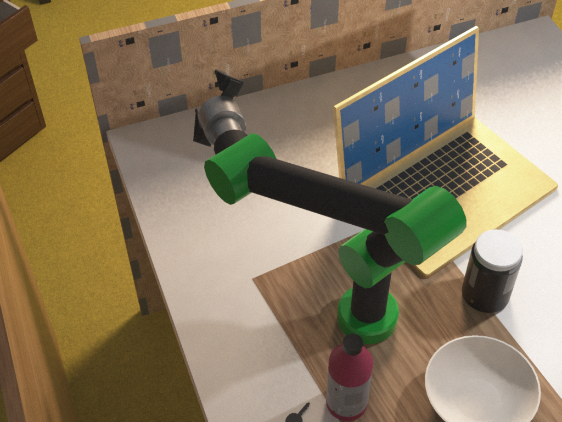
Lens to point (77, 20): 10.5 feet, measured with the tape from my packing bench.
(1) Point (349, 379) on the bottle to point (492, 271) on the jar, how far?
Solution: 1 foot
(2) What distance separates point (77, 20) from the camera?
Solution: 10.5 feet
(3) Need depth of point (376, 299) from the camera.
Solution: 5 feet
